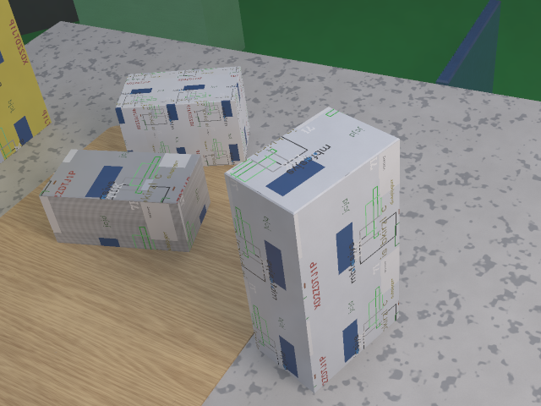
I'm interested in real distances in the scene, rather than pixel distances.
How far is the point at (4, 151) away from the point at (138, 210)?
9.7 inches
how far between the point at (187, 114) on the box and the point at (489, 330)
13.3 inches
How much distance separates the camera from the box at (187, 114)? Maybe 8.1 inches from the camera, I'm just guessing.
27.5 inches
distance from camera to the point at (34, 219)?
27.7 inches
